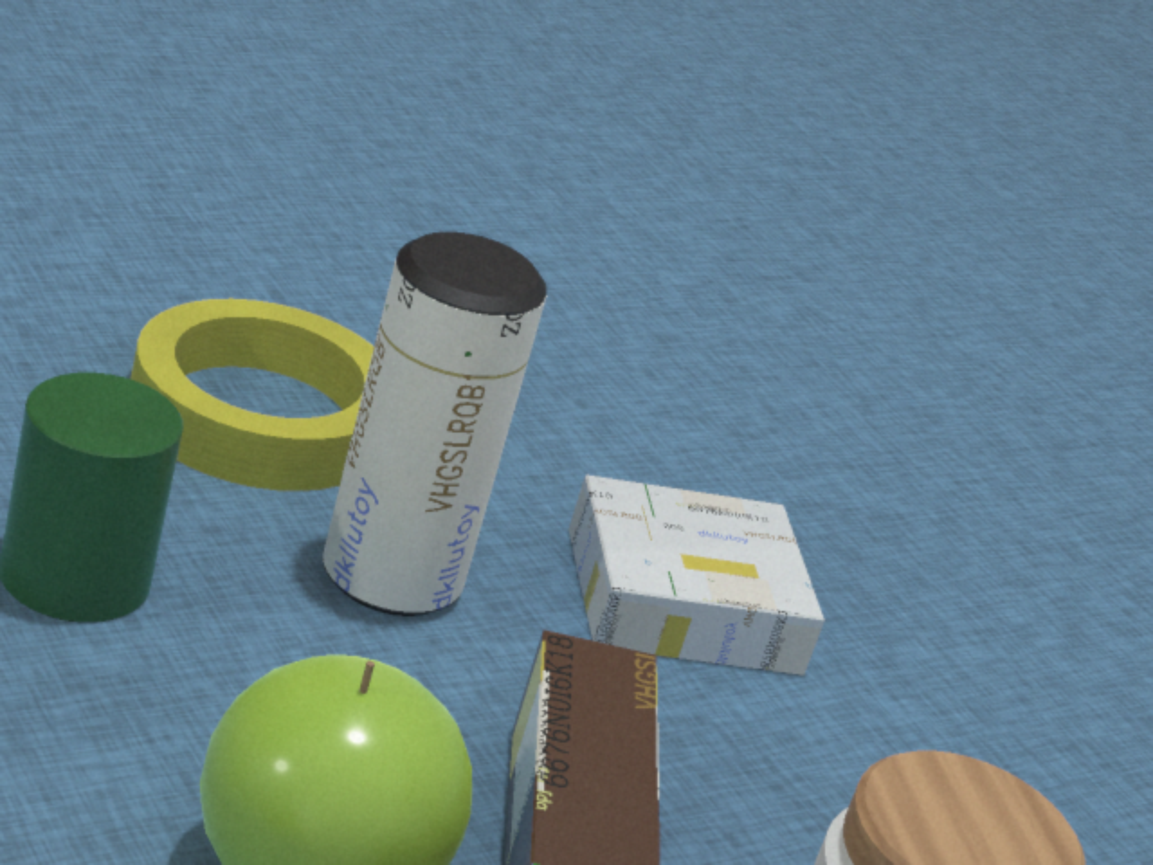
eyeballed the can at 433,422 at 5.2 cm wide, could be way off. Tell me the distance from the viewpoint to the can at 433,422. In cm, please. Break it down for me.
Actual size ≈ 5.1 cm
Edges: (361, 406), (502, 442)
Size in pixels = √((502 - 361)² + (442 - 406)²) = 146 px
Focal length ≈ 2390 px
Distance = focal length · actual size / size in pixels = 2390 · 5.1 / 146 = 83.5 cm
